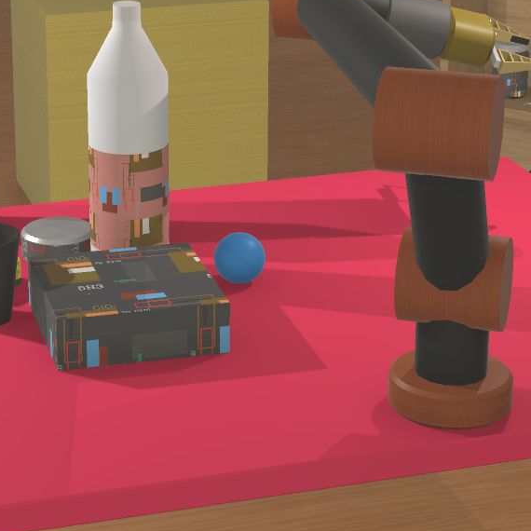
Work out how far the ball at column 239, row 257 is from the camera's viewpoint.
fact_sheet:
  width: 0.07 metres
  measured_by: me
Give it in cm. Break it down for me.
Actual size ≈ 7.0 cm (your figure)
Endpoints: (221, 240), (257, 275)
Size in pixels = √((257 − 221)² + (275 − 240)²) = 50 px
Focal length ≈ 1860 px
Distance from the camera = focal length × actual size ÷ size in pixels = 1860 × 7.0 ÷ 50 = 260.4 cm
